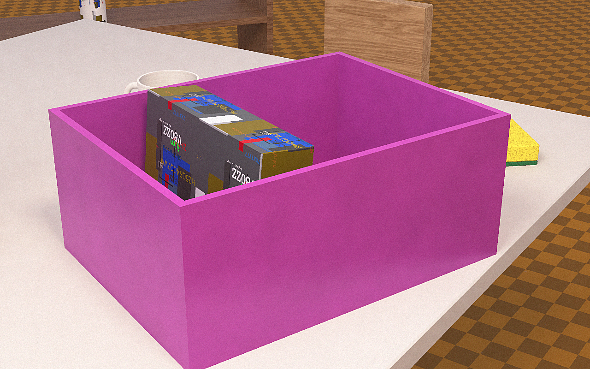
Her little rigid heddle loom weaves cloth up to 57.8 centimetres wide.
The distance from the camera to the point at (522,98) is 357.7 centimetres.
